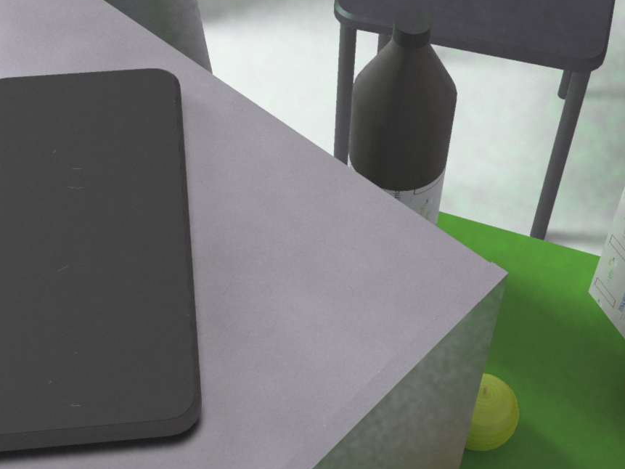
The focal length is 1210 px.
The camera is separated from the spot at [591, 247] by 223 centimetres.
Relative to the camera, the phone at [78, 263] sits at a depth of 40 centimetres.
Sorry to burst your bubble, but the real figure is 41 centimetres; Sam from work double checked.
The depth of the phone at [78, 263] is 41 centimetres.
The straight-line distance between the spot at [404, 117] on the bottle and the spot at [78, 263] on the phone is 63 centimetres.
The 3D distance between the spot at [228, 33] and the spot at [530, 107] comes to 67 centimetres.
